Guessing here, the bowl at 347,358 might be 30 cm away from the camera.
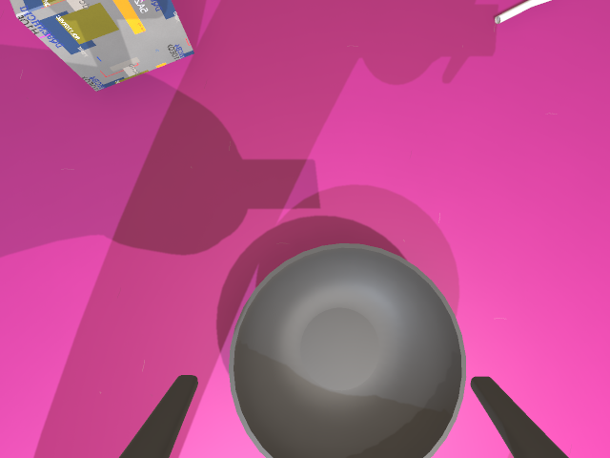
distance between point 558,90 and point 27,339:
47.3 cm
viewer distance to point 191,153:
27.2 cm
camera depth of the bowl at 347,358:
25.2 cm
